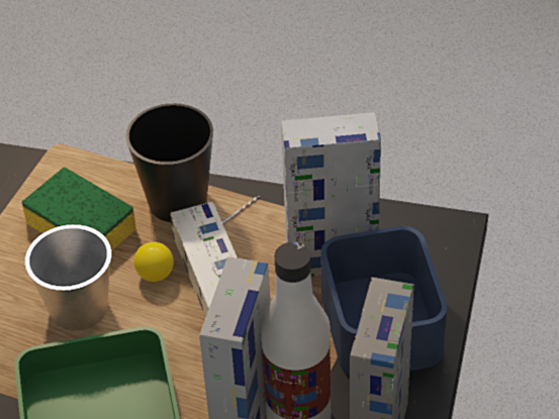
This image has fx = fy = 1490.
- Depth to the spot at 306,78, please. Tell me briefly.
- 8.9ft or so.
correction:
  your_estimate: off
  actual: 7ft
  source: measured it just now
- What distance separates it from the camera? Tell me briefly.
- From what you told me, 7ft.
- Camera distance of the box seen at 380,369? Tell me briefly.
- 3.2ft from the camera.
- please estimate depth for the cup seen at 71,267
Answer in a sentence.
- The camera is 3.8ft from the cup seen at 71,267.
